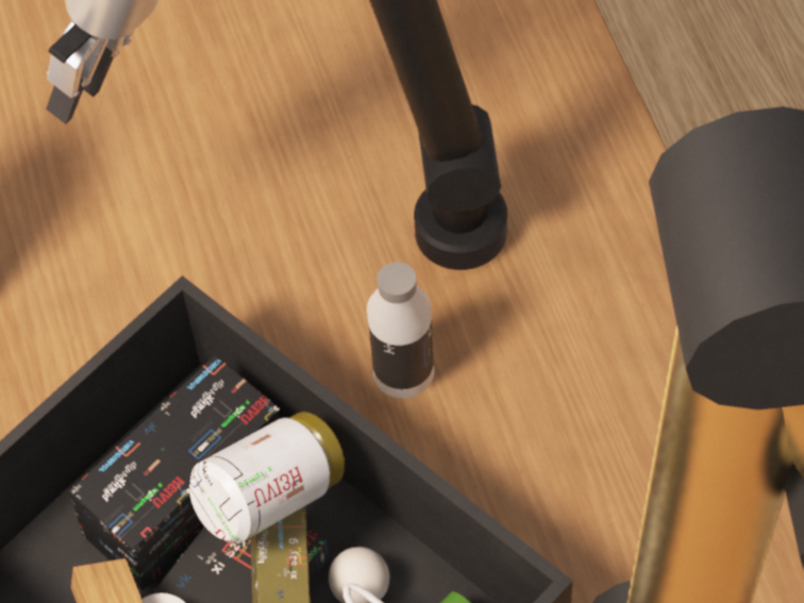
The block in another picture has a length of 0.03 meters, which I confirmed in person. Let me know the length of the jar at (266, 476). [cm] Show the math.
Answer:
Distance from the camera ≈ 154.3 cm
Endpoints: (198, 515), (335, 436)
Span in the image = sqrt((335 - 198)^2 + (515 - 436)^2) = 158 px
Focal length ≈ 2080 px
True span = distance from the camera * span in the image / focal length = 154.3 * 158 / 2080 = 11.7 cm
